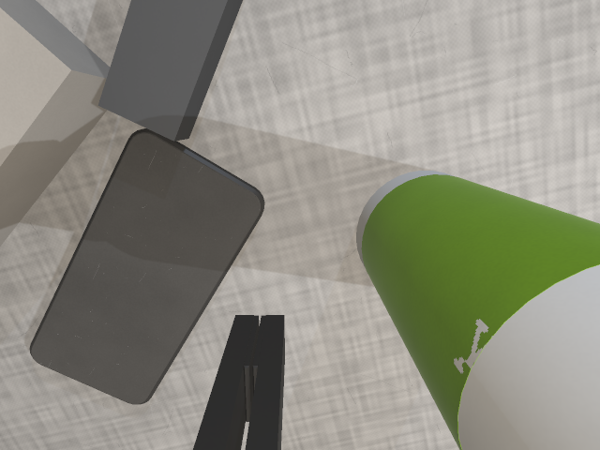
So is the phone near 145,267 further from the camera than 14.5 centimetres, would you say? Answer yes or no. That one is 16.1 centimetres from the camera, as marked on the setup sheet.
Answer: Yes
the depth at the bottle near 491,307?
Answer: 6.6 centimetres
